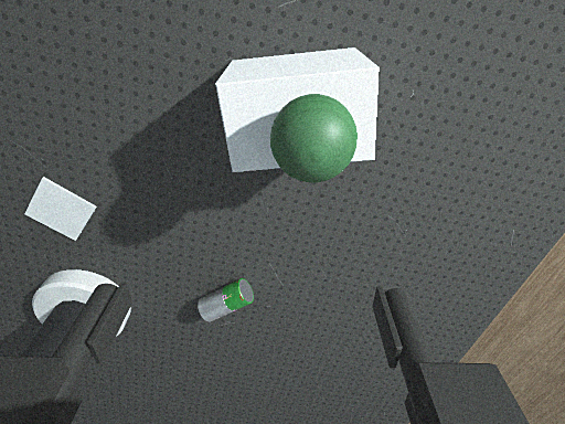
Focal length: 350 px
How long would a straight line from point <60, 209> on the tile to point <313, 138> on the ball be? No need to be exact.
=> roughly 26cm
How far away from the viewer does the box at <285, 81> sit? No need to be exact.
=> It's 18cm away.
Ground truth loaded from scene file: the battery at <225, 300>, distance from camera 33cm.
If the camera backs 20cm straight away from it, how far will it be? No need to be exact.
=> It works out to 53cm.
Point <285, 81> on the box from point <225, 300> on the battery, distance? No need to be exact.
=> I get 22cm.
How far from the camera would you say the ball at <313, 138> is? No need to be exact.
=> Depth: 15cm.
